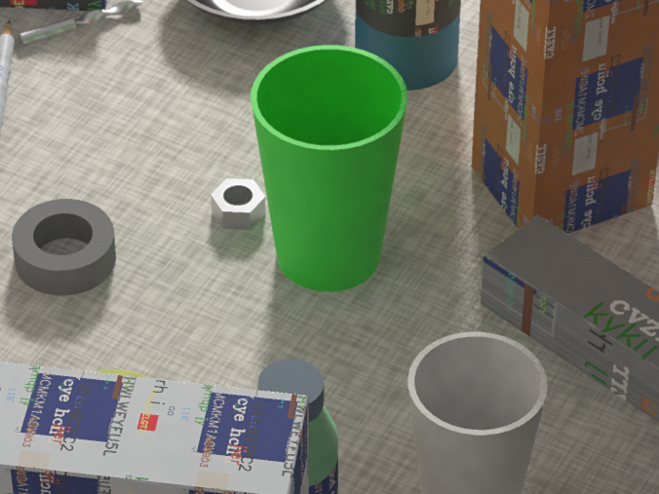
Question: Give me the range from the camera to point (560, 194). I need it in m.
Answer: 1.451

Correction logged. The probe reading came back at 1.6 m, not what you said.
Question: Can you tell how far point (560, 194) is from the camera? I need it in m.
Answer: 1.6

